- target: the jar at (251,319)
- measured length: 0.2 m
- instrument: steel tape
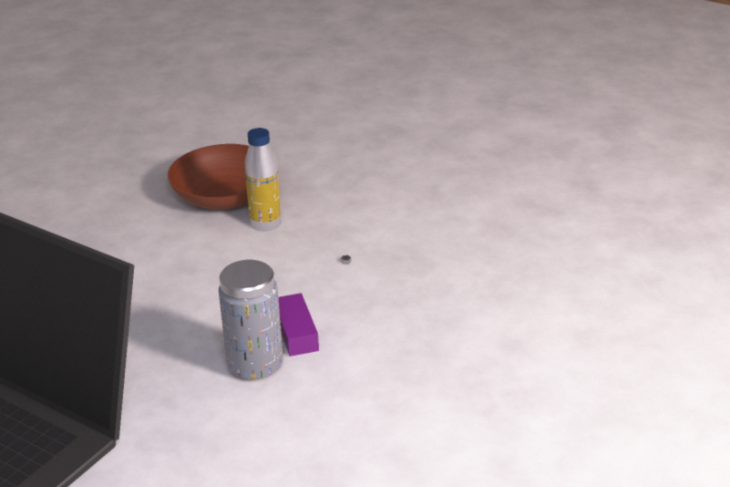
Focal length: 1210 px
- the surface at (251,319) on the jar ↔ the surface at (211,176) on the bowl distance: 0.7 m
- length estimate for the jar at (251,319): 0.2 m
